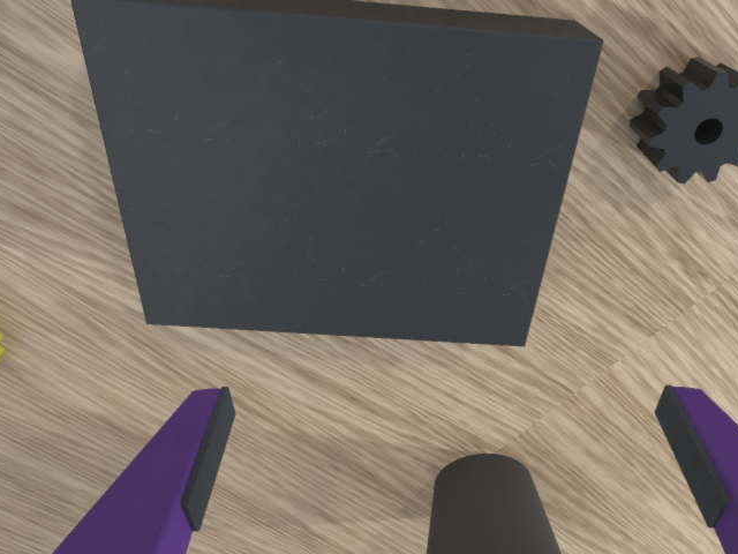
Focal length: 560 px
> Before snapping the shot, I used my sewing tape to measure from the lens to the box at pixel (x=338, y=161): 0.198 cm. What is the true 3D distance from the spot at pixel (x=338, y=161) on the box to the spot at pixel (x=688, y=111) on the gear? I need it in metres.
0.129 m.
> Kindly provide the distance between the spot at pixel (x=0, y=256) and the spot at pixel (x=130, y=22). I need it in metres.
0.158 m.
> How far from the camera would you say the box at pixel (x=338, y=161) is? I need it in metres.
That 0.198 cm doesn't fit this picture. I'd estimate 0.198 m.
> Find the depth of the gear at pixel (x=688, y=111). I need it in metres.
0.195 m.
